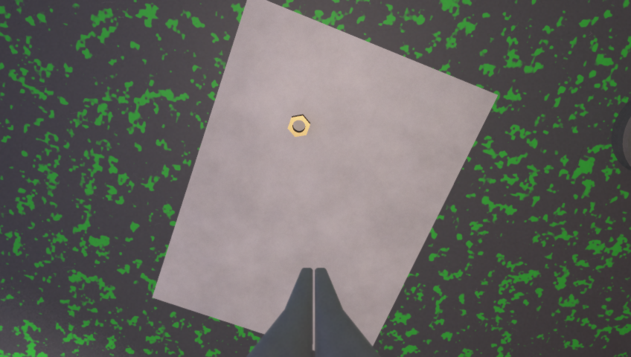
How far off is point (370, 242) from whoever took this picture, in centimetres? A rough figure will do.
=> 48 centimetres
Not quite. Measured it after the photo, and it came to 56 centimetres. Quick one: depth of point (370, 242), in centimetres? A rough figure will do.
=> 56 centimetres
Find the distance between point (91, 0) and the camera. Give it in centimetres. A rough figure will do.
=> 48 centimetres
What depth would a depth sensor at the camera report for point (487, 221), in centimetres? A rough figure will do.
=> 55 centimetres
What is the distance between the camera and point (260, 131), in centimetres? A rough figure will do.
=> 52 centimetres
